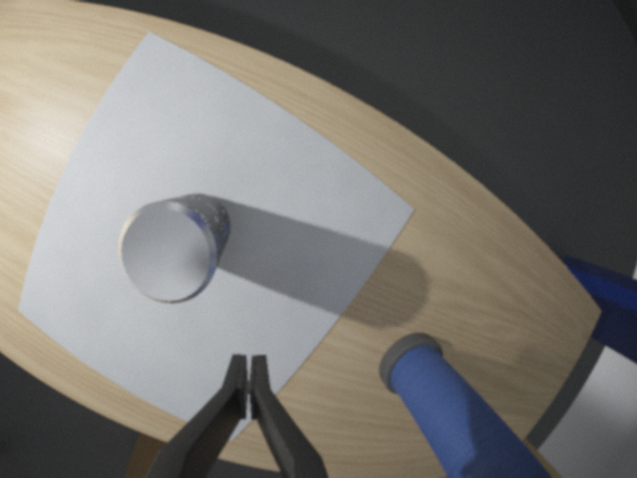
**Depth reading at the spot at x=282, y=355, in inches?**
12.7 inches.

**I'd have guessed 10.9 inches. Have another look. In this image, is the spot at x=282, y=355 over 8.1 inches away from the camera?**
Yes.

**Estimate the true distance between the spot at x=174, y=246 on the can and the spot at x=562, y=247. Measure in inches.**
93.4 inches.

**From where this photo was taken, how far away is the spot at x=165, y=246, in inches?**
6.2 inches.

